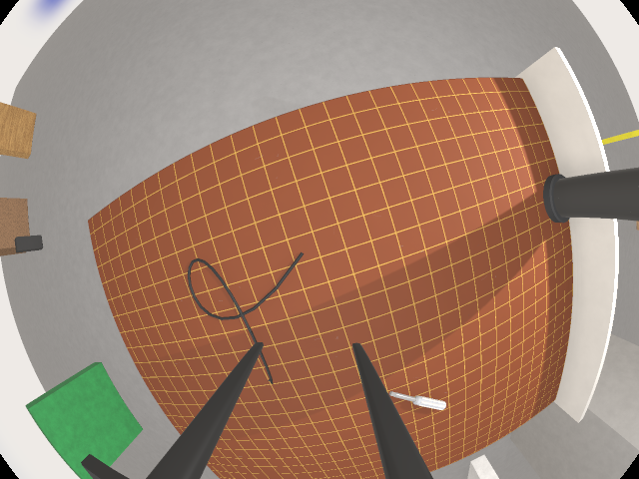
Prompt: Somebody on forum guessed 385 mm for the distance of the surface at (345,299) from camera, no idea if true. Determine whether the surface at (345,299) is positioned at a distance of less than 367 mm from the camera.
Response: yes

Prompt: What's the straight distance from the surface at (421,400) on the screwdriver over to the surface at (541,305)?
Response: 287 mm

